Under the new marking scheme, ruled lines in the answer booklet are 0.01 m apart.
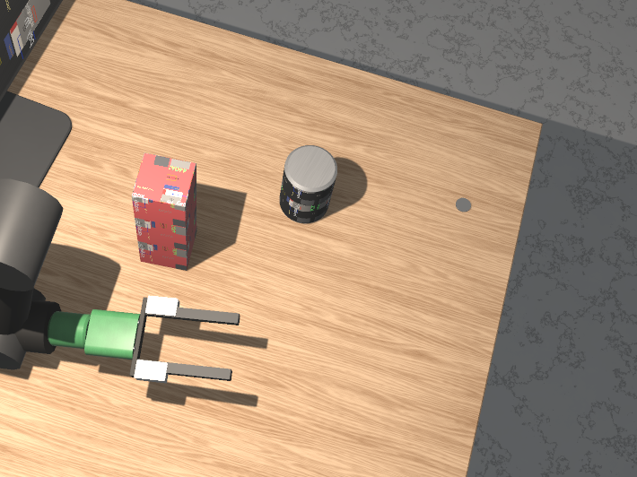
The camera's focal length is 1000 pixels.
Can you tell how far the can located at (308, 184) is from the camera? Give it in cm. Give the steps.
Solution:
Real span ≈ 7.0 cm
Edges: (283, 178), (332, 190)
Span in the image = √((332 − 283)² + (190 − 178)²) = 50 px
Depth = focal length × real span ÷ span in the image = 1000 × 7.0 ÷ 50 = 140.0 cm
